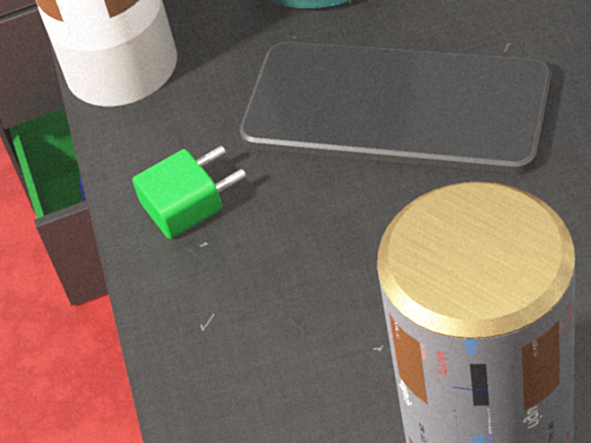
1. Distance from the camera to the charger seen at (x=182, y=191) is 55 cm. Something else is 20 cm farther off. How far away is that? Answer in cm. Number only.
75
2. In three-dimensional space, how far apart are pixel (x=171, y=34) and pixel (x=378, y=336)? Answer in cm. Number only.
18
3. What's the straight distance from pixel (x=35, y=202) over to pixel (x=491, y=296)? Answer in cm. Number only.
100.5
